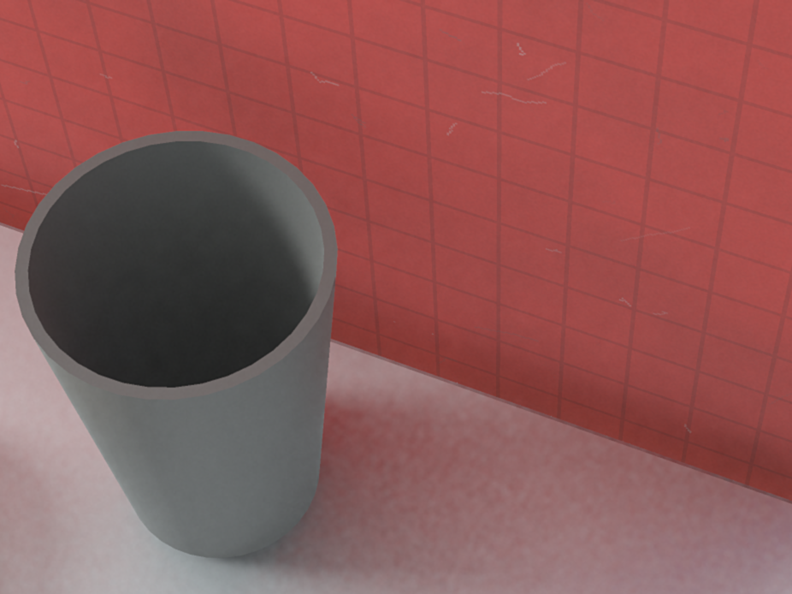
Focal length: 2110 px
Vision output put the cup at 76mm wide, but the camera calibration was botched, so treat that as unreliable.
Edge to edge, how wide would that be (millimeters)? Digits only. 69
